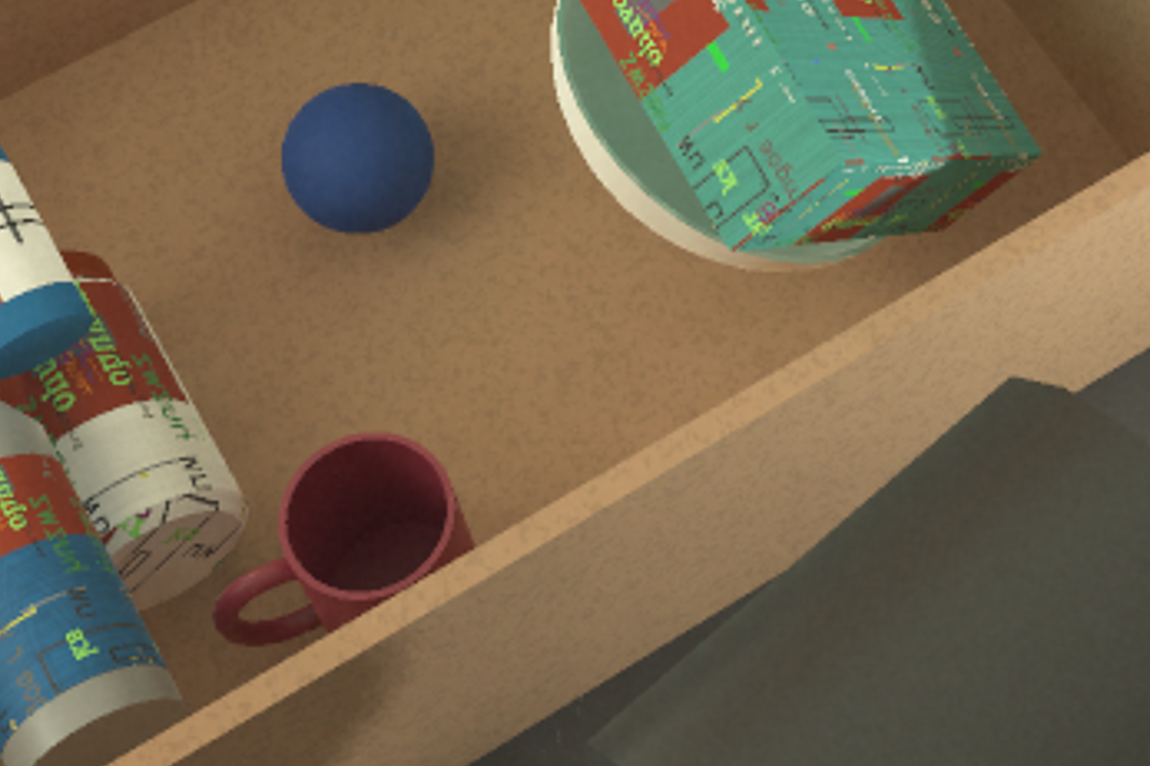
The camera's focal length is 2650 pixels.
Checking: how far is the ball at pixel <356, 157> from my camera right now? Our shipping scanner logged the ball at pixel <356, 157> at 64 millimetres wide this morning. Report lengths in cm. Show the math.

True span ~ 6.4 cm (as stated)
Endpoints: (283, 159), (432, 159)
Span in pixels = 432 - 283 = 149 px
Distance from the camera = focal length * true span / span in pixels = 2650 * 6.4 / 149 = 113.8 cm
